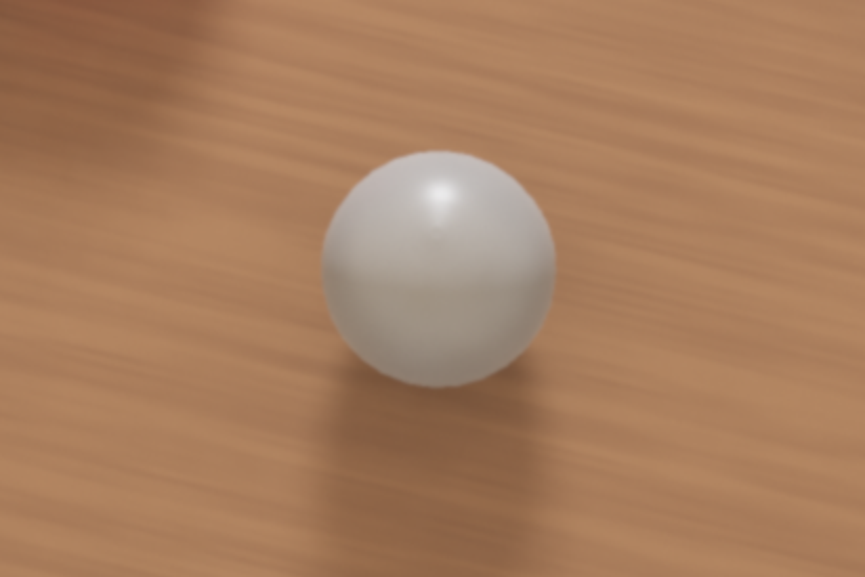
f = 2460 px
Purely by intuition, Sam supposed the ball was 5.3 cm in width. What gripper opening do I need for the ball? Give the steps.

Distance ≈ 68.5 cm
Opposite edges: (355, 187), (520, 352)
Size in pixels = √((520 − 355)² + (352 − 187)²) = 233 px
True size = distance × size in pixels / focal length = 68.5 × 233 / 2460 = 6.5 cm
